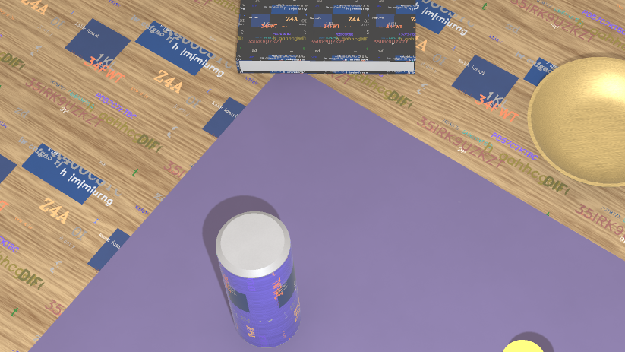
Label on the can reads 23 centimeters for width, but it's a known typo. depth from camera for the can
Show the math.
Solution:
Actual size ≈ 5.1 cm
Edges: (224, 285), (295, 273)
Size in pixels = √((295 - 224)² + (285 - 273)²) = 72 px
Focal length ≈ 1290 px
Distance from the camera = focal length · actual size / size in pixels = 1290 · 5.1 / 72 = 91.4 cm
